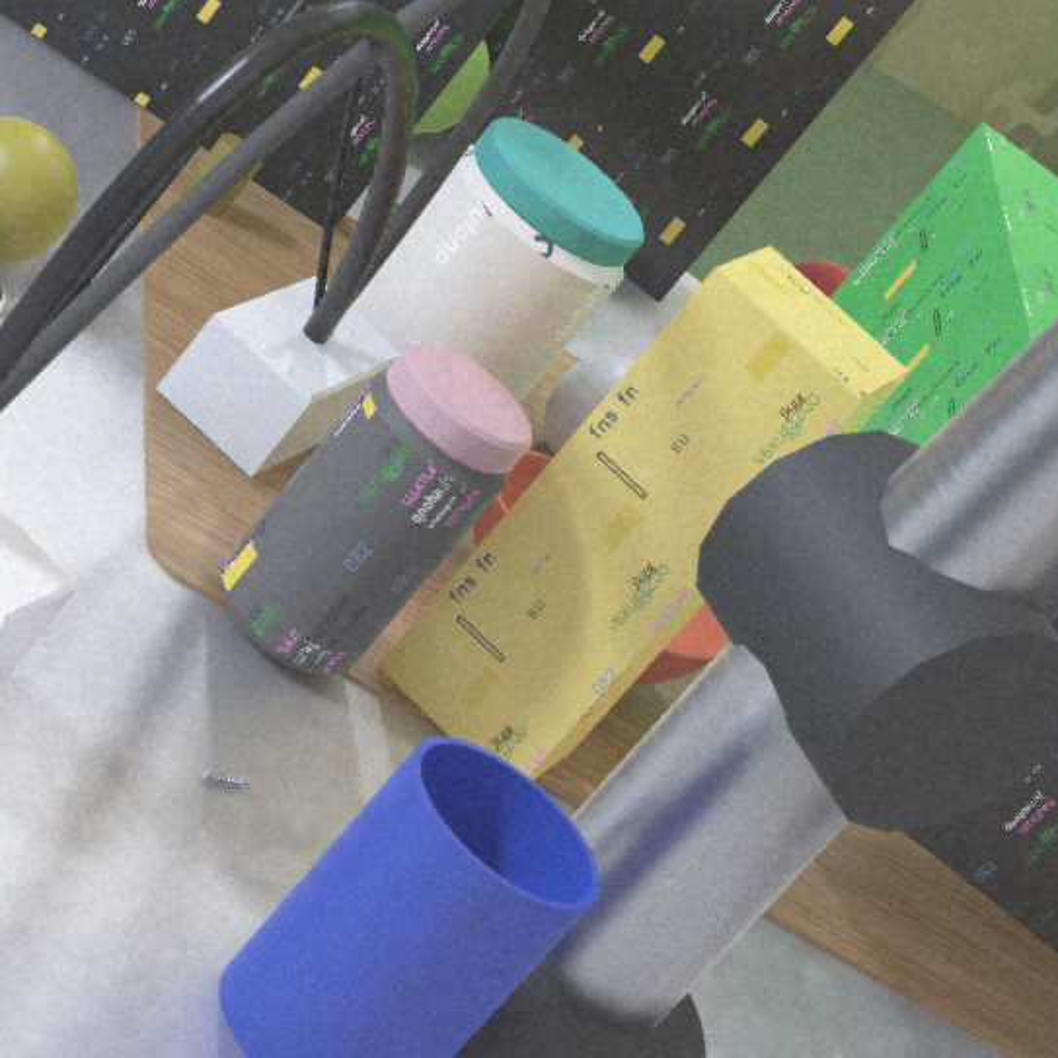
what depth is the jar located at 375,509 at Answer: ~126cm
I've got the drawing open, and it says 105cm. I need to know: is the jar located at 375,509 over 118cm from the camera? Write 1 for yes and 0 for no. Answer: 0
